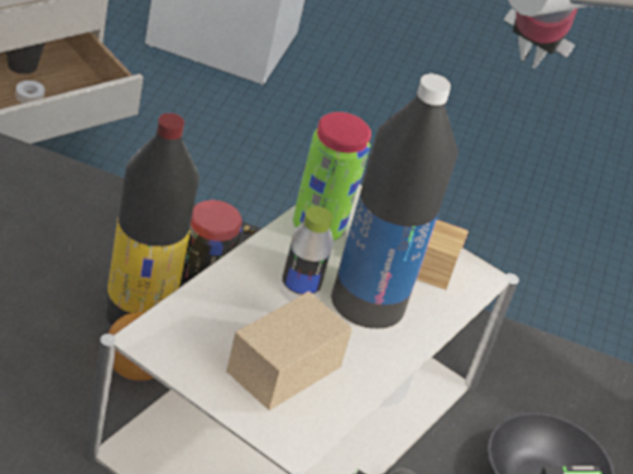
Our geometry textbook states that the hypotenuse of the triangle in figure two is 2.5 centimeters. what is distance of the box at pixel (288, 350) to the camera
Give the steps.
Physical size ~ 8.8 cm
Edges: (267, 314), (310, 384)
Size in the image = sqrt((310 - 267)**2 + (384 - 314)**2) = 82 px
Focal length ~ 1460 px
Depth = focal length * physical size / size in the image = 1460 * 8.8 / 82 = 156.7 cm
